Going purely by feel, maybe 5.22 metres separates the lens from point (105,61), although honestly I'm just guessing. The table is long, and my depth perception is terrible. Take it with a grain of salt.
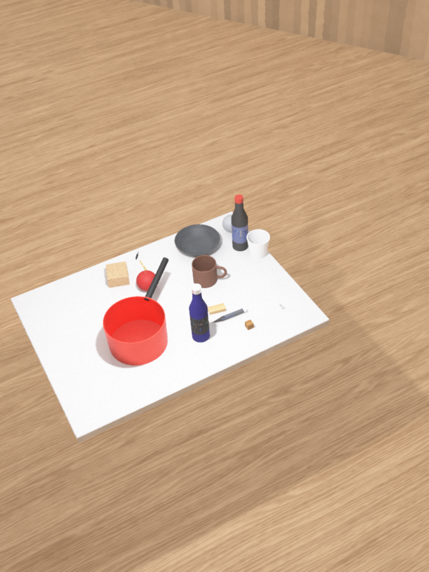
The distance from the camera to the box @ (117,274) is 2.48 metres.
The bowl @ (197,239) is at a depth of 2.65 metres.
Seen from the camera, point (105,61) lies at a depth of 5.17 metres.
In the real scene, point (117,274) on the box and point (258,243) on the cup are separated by 0.53 metres, point to point.
